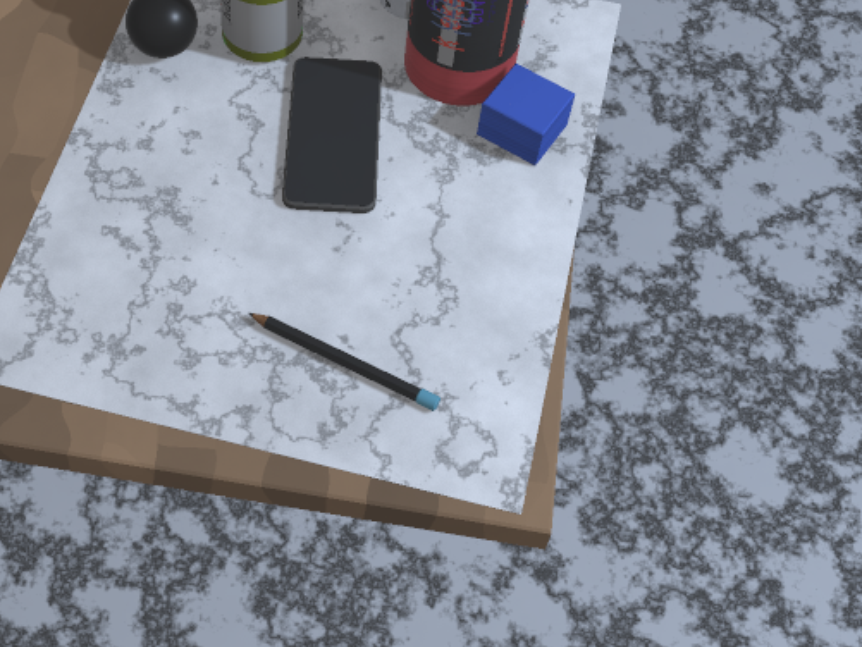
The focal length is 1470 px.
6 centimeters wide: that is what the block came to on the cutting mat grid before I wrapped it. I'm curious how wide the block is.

6 centimeters.

